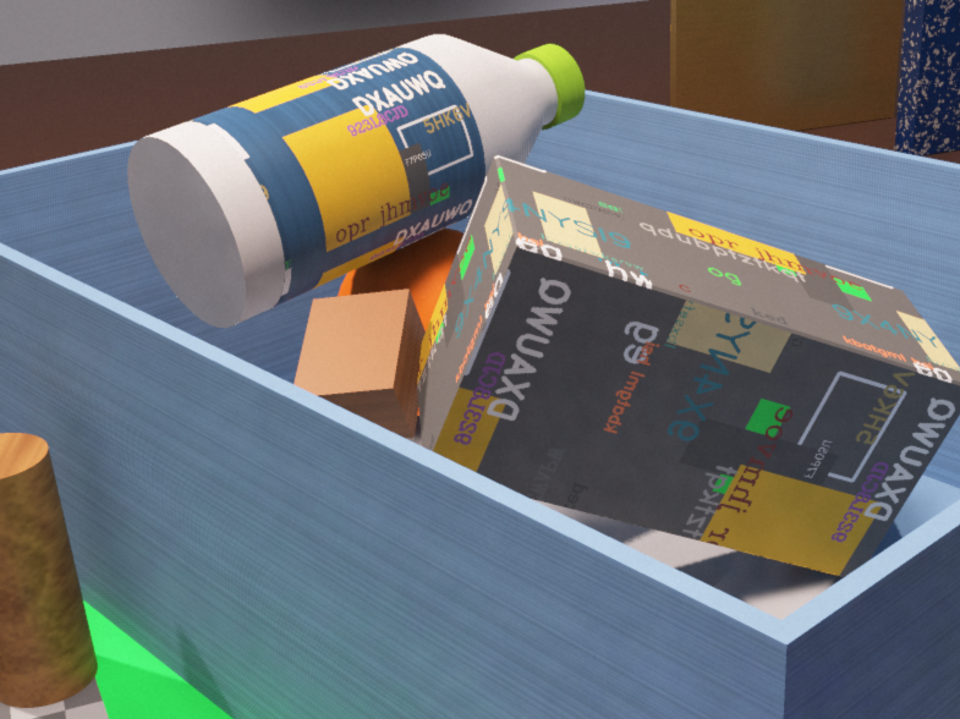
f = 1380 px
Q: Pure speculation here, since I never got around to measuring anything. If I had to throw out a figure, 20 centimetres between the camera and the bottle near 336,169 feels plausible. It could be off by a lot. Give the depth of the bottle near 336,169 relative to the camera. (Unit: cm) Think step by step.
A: Actual span: about 6.3 cm
Edge pixels: (331, 71), (396, 249)
Span in the image = sqrt((396 - 331)^2 + (249 - 71)^2) = 189 px
Depth = focal length * actual span / span in the image = 1380 * 6.3 / 189 = 46.0 cm
